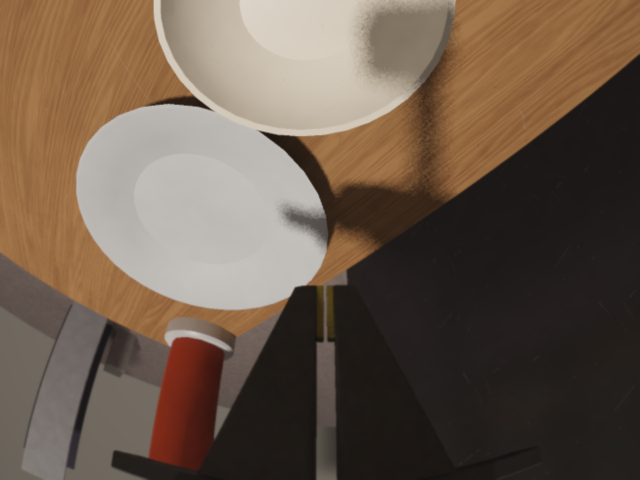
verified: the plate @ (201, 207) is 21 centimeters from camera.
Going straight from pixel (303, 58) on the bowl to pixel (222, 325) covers 32 centimeters.
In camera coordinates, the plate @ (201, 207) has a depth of 21 centimeters.
